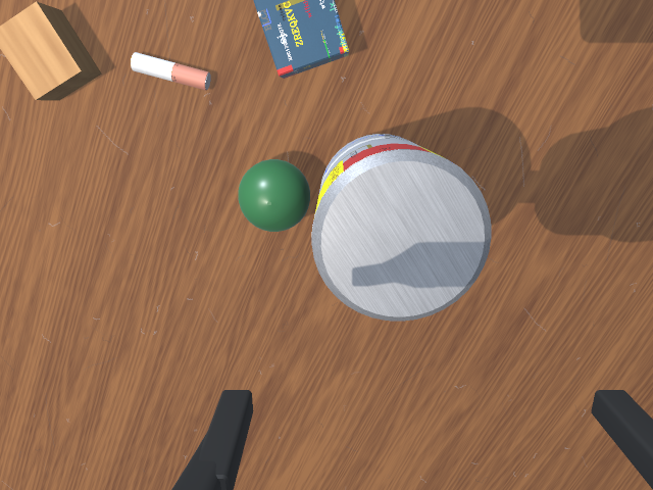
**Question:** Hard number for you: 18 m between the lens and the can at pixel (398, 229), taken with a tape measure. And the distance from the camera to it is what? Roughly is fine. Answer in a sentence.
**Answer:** That 18 m doesn't fit this picture. I'd estimate 18 centimetres.

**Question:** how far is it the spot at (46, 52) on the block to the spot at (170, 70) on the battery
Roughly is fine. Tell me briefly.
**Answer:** roughly 6 centimetres

